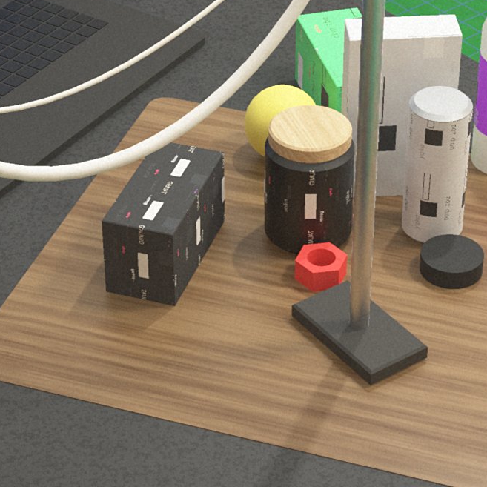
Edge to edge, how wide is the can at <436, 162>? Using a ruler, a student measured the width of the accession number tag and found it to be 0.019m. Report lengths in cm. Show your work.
Distance ≈ 147.4 cm
Edge pixels: (406, 163), (467, 167)
Span in pixels = √((467 − 406)² + (167 − 163)²) = 61 px
Focal length ≈ 1750 px
Real span = distance × span in pixels / focal length = 147.4 × 61 / 1750 = 5.1 cm
